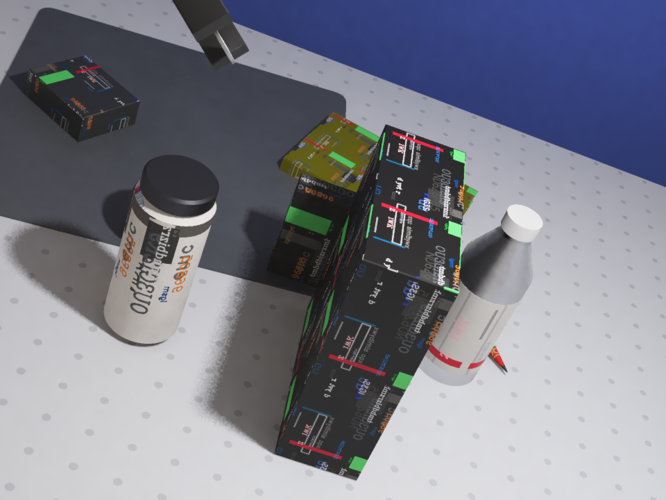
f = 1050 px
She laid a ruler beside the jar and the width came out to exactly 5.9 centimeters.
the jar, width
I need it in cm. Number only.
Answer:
5.9
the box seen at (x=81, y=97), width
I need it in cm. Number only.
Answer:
9.3
